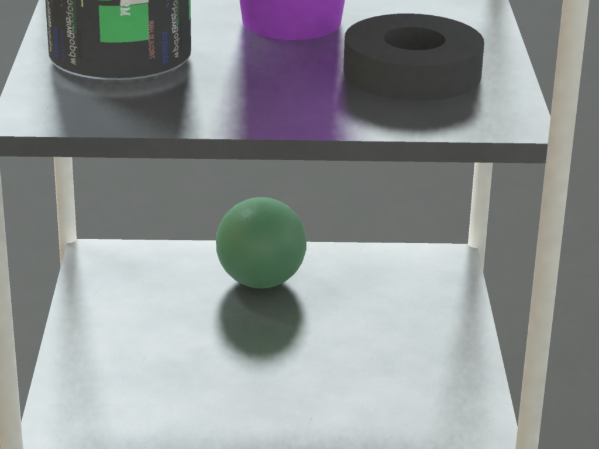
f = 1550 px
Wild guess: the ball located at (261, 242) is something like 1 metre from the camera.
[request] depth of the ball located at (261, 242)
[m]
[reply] 0.935
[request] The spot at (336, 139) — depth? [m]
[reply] 0.729
